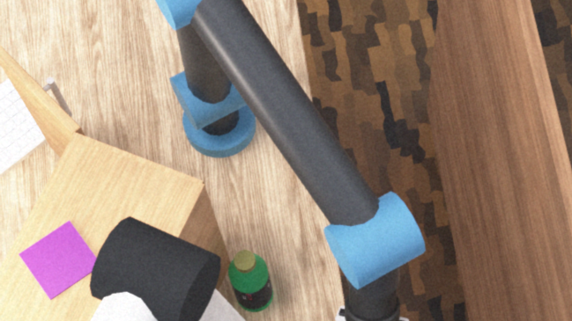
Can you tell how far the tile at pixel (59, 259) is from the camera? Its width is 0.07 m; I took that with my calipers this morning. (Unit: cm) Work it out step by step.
Actual span = 7.0 cm (your figure)
Opposite edges: (34, 277), (85, 242)
Apparent span = √((85 − 34)² + (277 − 242)²) = 62 px
Focal length ≈ 1100 px
Depth = focal length × actual span ÷ apparent span = 1100 × 7.0 ÷ 62 = 124.2 cm
